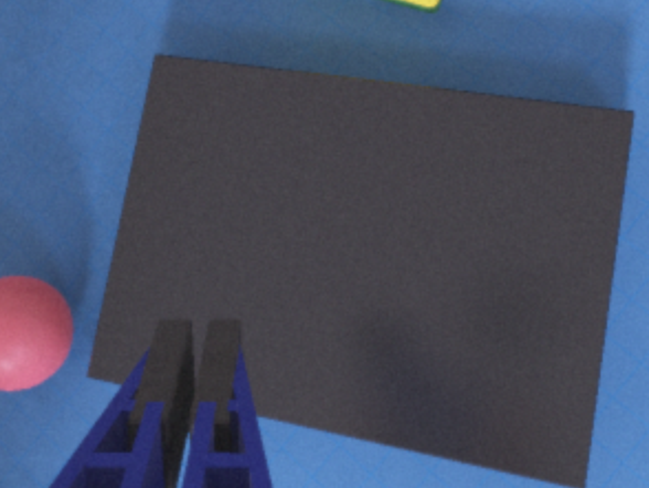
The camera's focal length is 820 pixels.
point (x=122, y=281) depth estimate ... 288 mm
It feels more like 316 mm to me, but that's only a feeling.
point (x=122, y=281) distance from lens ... 288 mm
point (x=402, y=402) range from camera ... 265 mm
